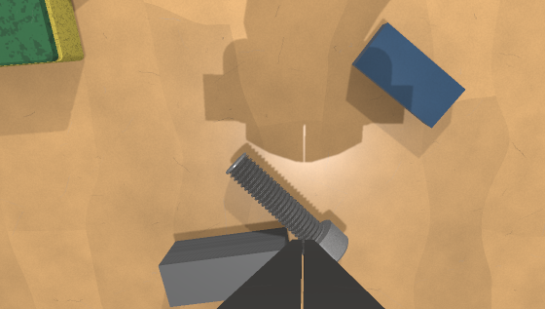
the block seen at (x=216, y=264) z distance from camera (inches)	8
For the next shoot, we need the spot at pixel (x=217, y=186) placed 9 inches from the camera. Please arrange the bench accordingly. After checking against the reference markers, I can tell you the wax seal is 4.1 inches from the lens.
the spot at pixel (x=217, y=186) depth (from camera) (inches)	8.7
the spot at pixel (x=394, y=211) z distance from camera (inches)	8.5
